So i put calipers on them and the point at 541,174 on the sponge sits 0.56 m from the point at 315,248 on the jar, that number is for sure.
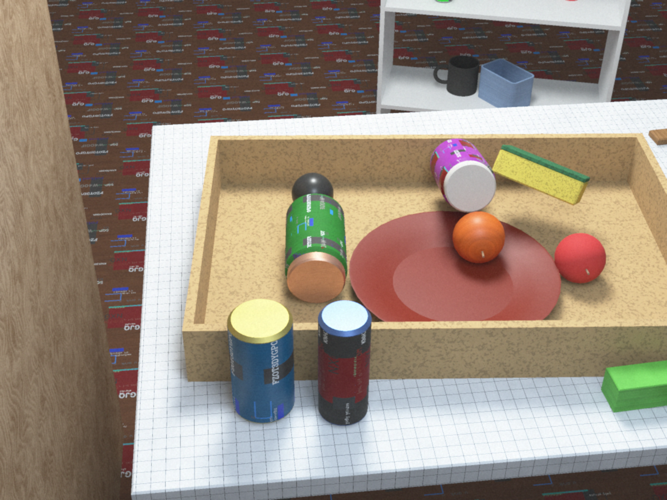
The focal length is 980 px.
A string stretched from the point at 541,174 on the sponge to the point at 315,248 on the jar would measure 0.56 m.
